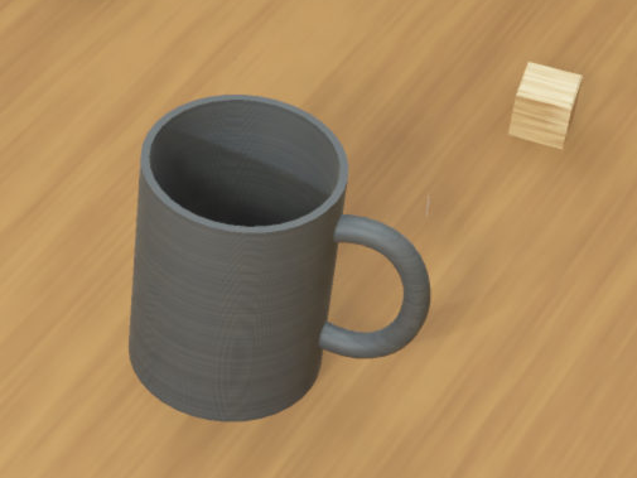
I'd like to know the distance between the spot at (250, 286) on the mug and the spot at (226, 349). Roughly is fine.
3cm
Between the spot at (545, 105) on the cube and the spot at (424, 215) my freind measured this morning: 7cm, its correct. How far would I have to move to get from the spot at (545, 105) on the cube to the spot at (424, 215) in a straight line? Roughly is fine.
7cm
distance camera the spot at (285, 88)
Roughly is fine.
98cm
